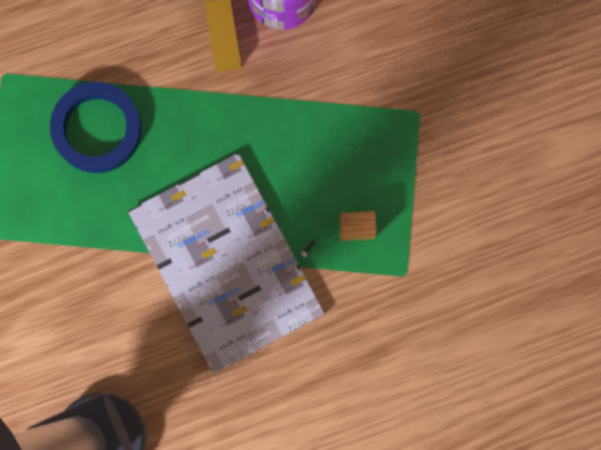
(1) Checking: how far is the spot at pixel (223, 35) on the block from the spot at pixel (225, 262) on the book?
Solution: around 0.28 meters
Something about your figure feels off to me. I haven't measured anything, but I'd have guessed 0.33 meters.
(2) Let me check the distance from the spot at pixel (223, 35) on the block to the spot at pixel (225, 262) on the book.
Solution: around 0.28 meters
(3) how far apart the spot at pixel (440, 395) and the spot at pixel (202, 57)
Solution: around 0.5 meters
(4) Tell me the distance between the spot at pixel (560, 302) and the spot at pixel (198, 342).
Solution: around 0.44 meters
